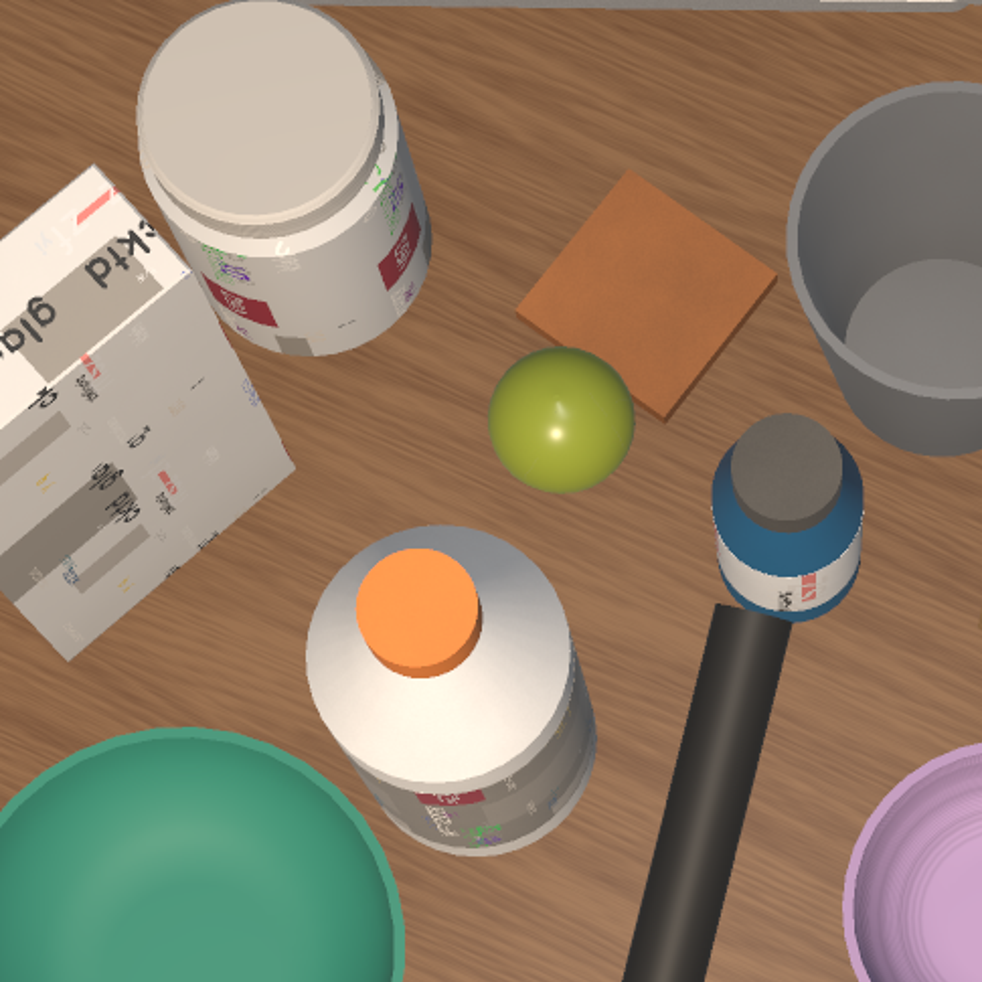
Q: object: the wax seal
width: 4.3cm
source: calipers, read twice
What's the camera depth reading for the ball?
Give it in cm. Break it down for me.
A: Real span: about 4.2 cm
Opposite edges: (488, 420), (634, 420)
Apparent span = 634 - 488 = 146 px
Focal length: about 3500 px
Distance = focal length * real span / apparent span = 3500 * 4.2 / 146 = 100.7 cm
